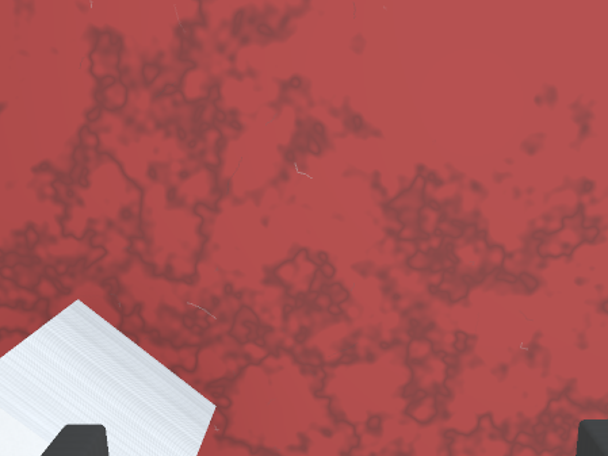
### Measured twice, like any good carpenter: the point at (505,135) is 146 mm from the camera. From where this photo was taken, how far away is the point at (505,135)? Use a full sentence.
The camera is separated from the point at (505,135) by 146 mm.

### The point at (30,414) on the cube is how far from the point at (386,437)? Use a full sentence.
The Euclidean distance from the point at (30,414) on the cube to the point at (386,437) measures 96 mm.

